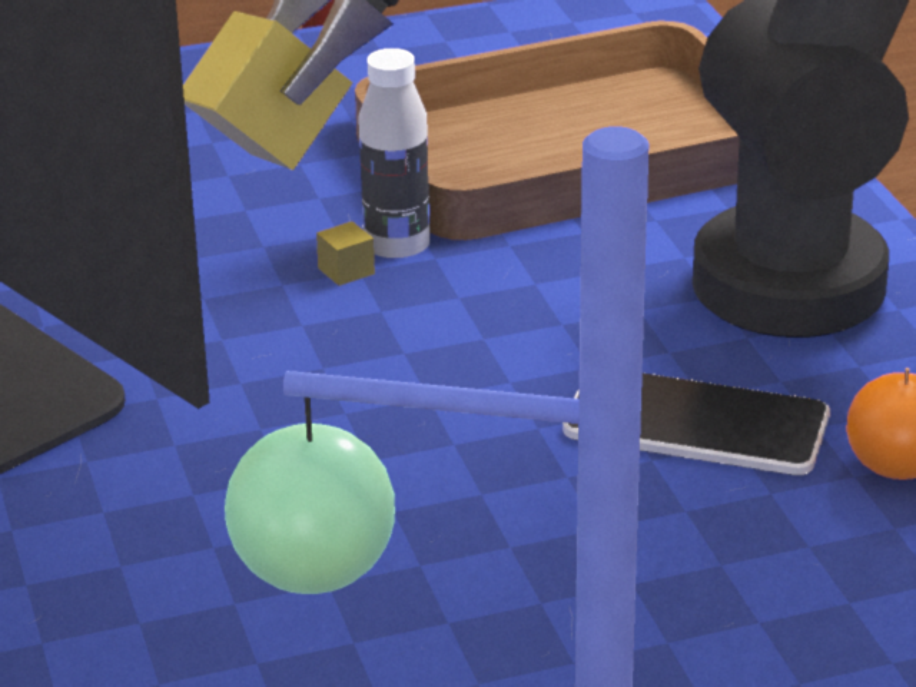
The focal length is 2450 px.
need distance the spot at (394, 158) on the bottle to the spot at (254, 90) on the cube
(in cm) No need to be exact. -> Approx. 24cm
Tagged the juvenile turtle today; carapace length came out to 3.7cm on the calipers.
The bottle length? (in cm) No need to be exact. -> Approx. 14cm
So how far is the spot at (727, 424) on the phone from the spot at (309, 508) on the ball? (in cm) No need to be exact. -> Approx. 57cm
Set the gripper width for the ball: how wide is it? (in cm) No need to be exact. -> Approx. 7cm
